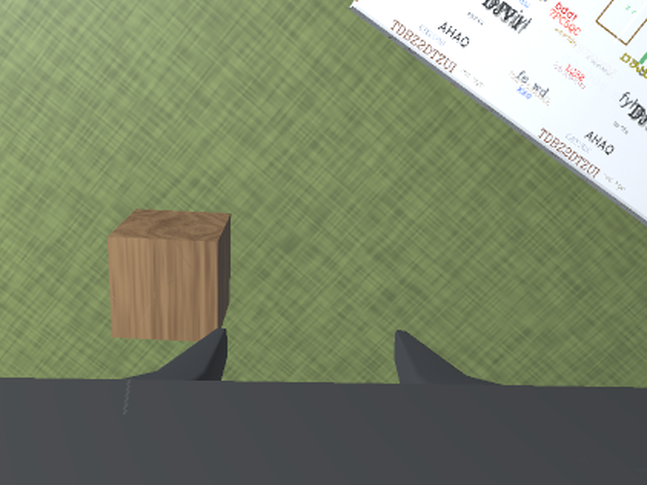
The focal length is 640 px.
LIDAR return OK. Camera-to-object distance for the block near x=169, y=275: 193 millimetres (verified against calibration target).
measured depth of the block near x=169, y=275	193 millimetres
